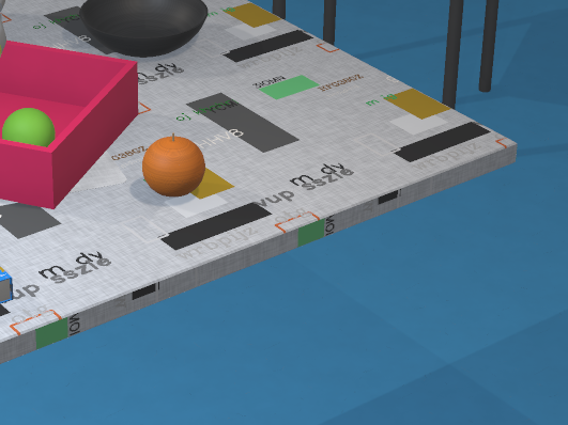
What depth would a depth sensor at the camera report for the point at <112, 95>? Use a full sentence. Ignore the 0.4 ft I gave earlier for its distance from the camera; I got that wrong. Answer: Relative to the camera, the point at <112, 95> sits at a depth of 7 ft.
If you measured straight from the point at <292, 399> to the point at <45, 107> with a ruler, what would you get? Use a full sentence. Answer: Taking depth into account, the point at <292, 399> and the point at <45, 107> are 3.1 ft apart.
